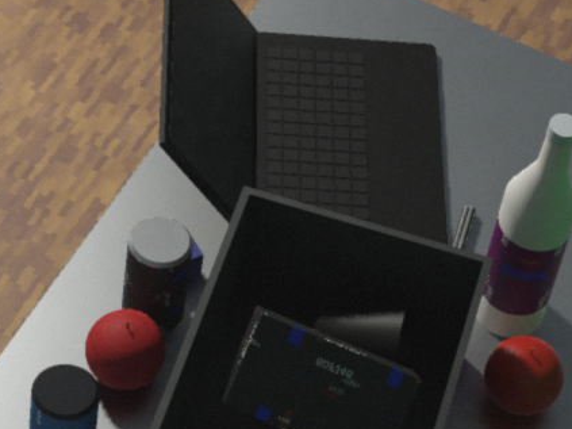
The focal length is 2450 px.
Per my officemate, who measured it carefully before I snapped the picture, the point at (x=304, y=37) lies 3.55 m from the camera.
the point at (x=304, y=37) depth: 3.55 m
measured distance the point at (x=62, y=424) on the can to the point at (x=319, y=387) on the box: 0.31 m
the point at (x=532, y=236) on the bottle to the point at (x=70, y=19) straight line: 1.78 m
